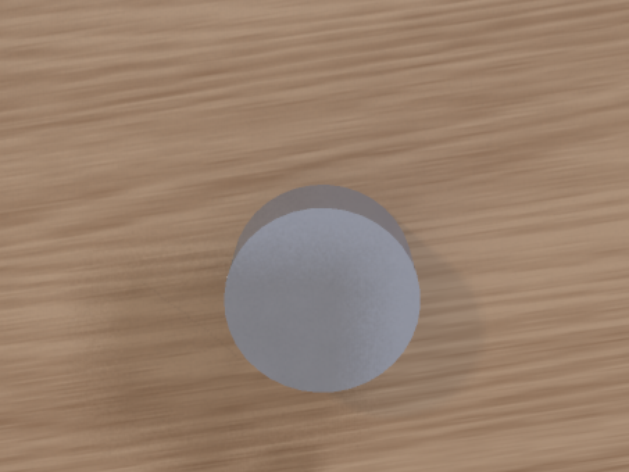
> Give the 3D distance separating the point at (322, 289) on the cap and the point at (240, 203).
Straight line: 2.8 cm.
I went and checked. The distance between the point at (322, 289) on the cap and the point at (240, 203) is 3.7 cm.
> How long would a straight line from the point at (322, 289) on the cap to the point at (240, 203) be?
Straight line: 3.7 cm.
